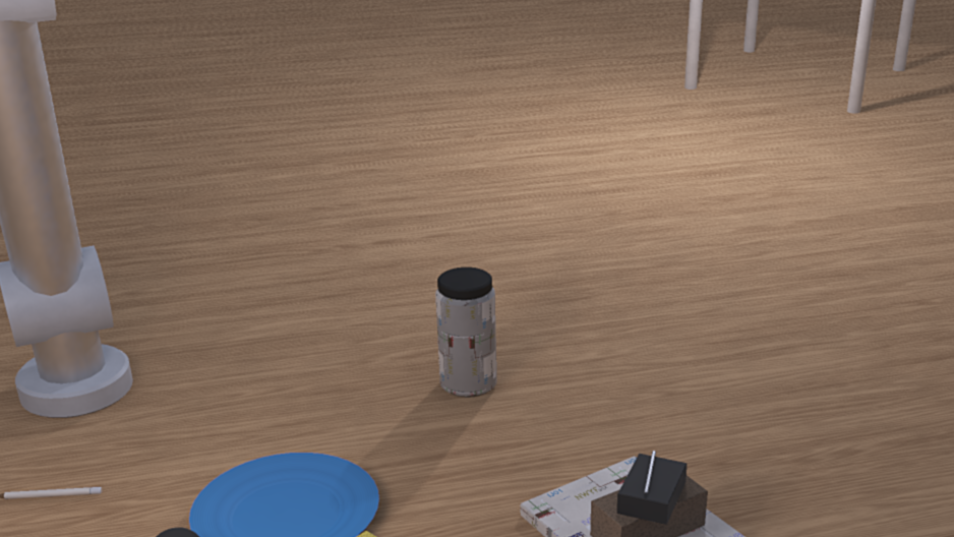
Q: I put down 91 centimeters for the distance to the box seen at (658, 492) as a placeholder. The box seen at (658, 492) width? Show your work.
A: Depth ~ 111.7 cm
Opposite edges: (624, 482), (680, 494)
Size in the image = sqrt((680 - 624)**2 + (494 - 482)**2) = 57 px
Focal length ~ 1140 px
Physical size = depth * size in the image / focal length = 111.7 * 57 / 1140 = 5.6 cm
